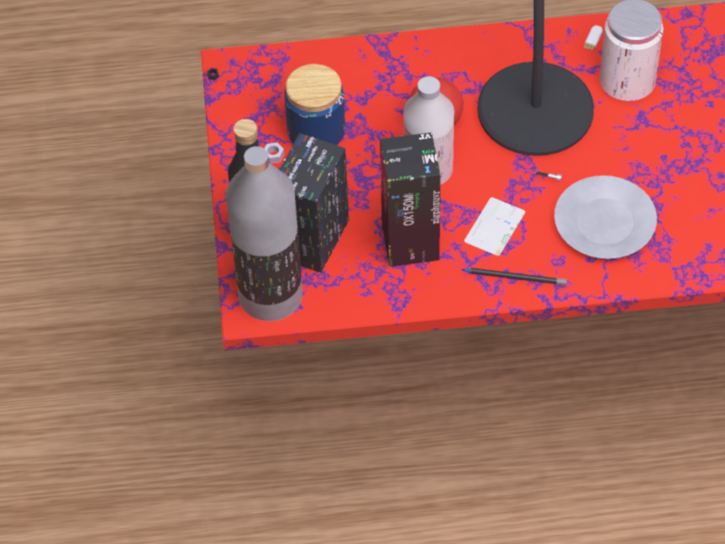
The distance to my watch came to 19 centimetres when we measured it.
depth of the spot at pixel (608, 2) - 406 centimetres
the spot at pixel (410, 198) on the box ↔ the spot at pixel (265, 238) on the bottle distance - 21 centimetres
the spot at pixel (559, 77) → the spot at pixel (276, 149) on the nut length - 43 centimetres
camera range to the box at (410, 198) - 284 centimetres
